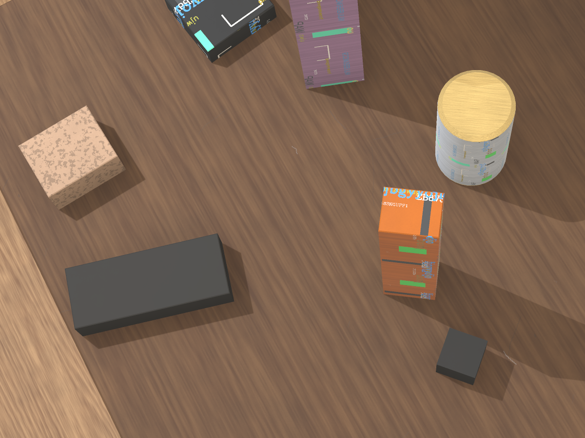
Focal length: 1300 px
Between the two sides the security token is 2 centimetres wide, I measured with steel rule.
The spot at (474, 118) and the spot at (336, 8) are 14.9 centimetres apart.
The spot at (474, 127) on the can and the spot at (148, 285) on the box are 32.3 centimetres apart.
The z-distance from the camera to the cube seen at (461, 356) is 112.3 centimetres.
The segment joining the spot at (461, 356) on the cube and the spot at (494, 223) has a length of 14 centimetres.
